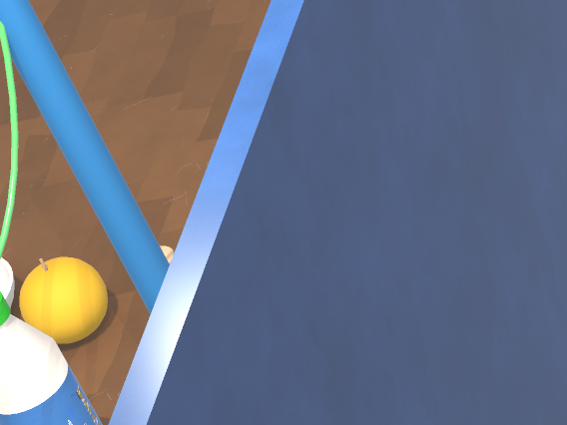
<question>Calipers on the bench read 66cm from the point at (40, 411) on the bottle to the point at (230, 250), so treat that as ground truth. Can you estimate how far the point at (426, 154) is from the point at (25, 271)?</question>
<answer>78cm</answer>
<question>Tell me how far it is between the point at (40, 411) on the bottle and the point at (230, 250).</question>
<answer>It comes to 66cm.</answer>
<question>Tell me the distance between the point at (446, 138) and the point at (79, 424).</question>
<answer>It comes to 48cm.</answer>
